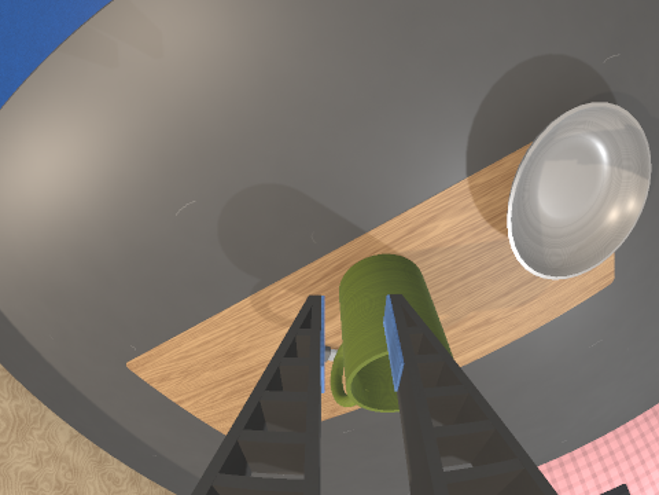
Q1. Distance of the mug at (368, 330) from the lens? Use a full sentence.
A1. The depth of the mug at (368, 330) is 20.8cm.

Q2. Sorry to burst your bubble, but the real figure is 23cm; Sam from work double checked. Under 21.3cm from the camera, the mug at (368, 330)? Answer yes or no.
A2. No.

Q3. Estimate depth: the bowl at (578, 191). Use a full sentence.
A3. The distance between the lens and the bowl at (578, 191) is 25.9cm.

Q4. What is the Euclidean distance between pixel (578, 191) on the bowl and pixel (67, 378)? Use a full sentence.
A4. In the real scene, pixel (578, 191) on the bowl and pixel (67, 378) are separated by 67.4cm, point to point.

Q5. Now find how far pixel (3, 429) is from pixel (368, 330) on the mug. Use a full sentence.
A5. Going straight from pixel (368, 330) on the mug to pixel (3, 429) covers 62.9cm.

